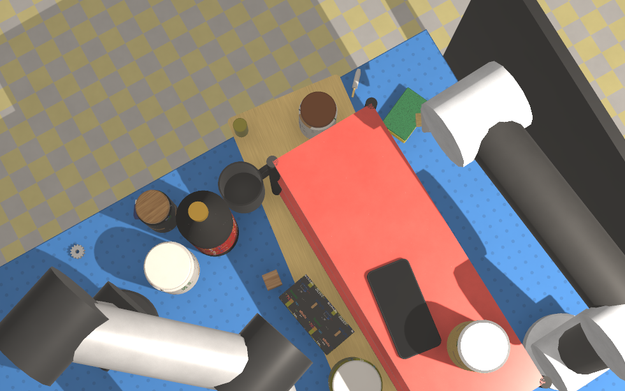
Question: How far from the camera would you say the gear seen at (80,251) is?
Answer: Looks like 1.8m.

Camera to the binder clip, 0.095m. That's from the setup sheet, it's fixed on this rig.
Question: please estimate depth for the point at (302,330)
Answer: Looks like 1.79m.

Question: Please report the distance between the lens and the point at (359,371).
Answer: Its depth is about 1.65m.

